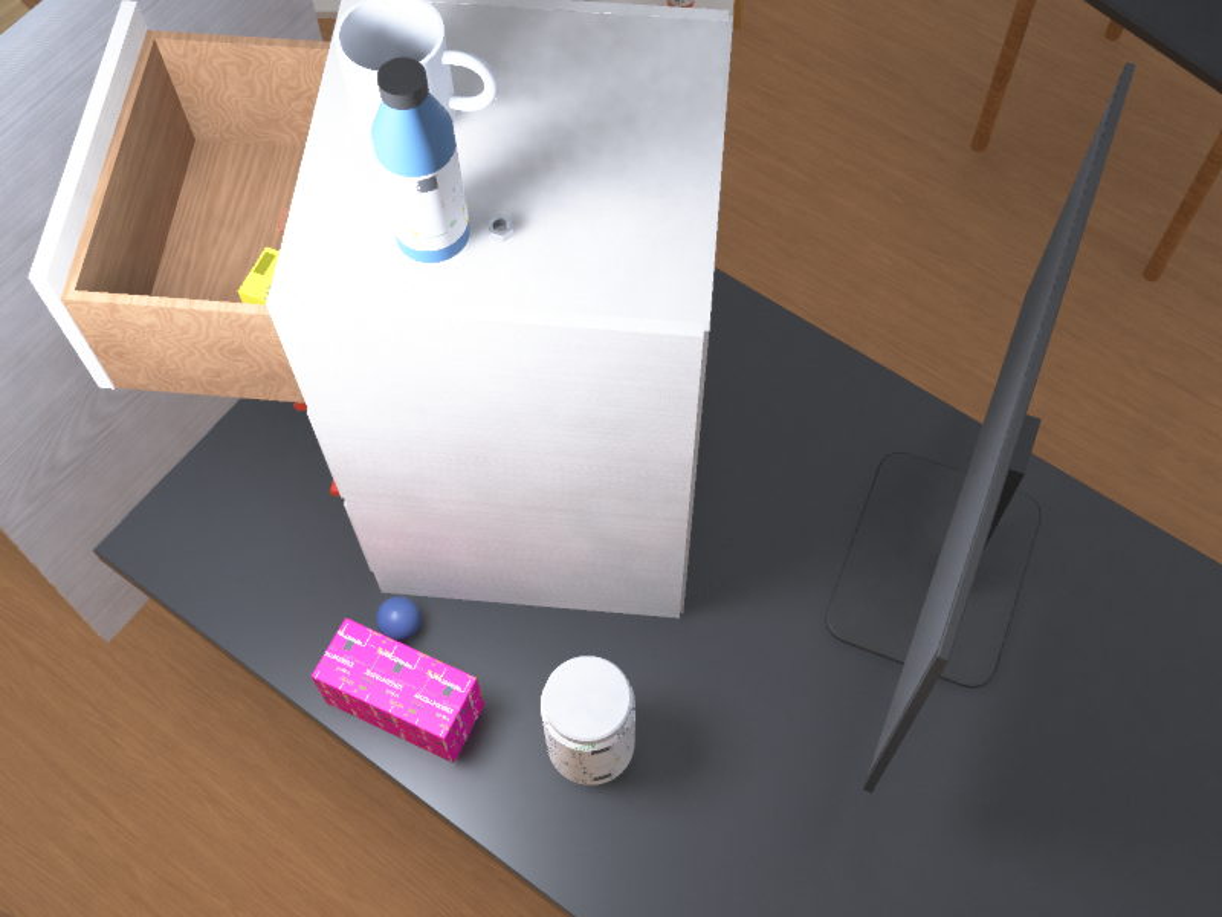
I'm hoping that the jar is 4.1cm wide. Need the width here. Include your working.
Distance from the camera ≈ 124.4 cm
Opposite edges: (543, 720), (634, 720)
Apparent size = 634 − 543 = 91 px
Focal length ≈ 1450 px
True size = distance from the camera × apparent size / focal length = 124.4 × 91 / 1450 = 7.8 cm
